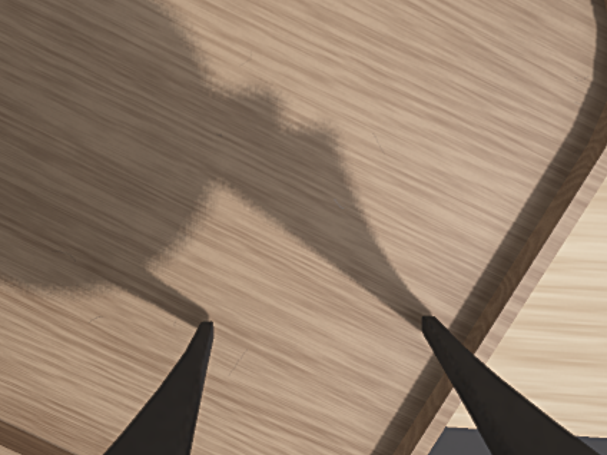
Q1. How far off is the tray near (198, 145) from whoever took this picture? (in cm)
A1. Approx. 12.8 centimeters

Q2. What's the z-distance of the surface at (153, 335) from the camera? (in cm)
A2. Approx. 14.1 centimeters

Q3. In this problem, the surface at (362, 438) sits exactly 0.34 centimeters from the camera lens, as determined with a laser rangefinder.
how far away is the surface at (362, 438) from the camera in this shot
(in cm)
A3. Roughly 14.9 centimeters. The 0.34 centimeters figure must have the wrong number or unit.

